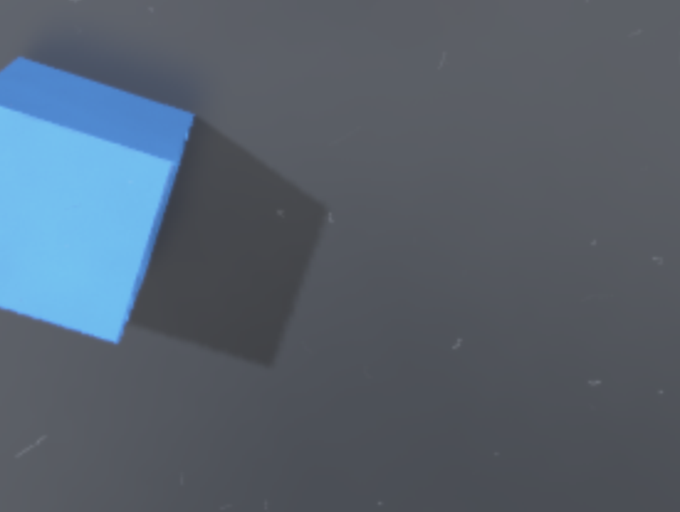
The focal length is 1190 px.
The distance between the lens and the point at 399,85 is 34 cm.
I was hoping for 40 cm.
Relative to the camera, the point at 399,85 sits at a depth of 34 cm.
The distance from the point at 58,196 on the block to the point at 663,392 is 20 cm.
